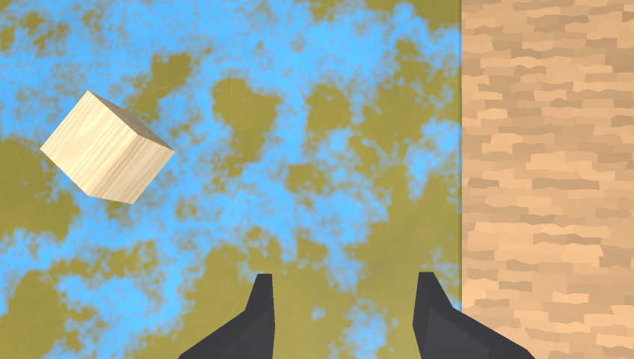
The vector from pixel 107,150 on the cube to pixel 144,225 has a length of 5.8 cm.
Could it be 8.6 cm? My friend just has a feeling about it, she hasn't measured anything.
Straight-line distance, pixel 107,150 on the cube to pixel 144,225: 5.8 cm.
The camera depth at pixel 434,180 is 26.6 cm.
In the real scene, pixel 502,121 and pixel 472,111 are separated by 6.5 cm, point to point.
